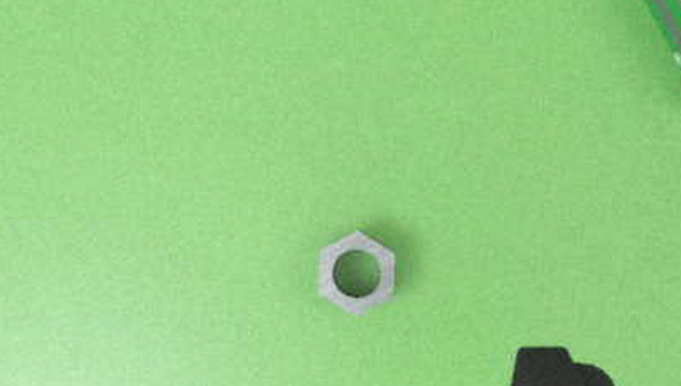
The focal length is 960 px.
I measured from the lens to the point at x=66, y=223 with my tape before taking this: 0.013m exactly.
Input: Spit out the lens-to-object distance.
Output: Roughly 0.265m. The 0.013m figure must have the wrong number or unit.
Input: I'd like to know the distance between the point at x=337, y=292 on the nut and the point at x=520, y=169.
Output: Just about 0.057m.
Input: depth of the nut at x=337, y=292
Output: It's roughly 0.248m from the lens.
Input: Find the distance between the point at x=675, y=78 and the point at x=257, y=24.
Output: About 0.108m, straight-line.
